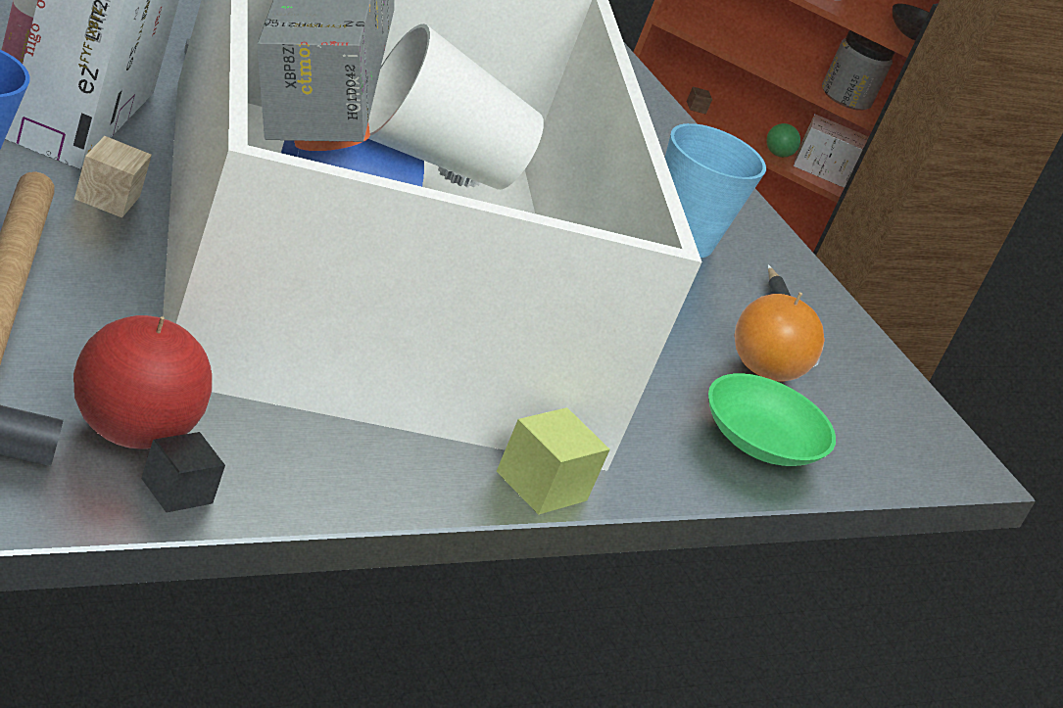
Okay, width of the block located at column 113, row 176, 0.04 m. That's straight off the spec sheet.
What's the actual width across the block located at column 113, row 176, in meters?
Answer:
I'll go with the given 0.04 m.
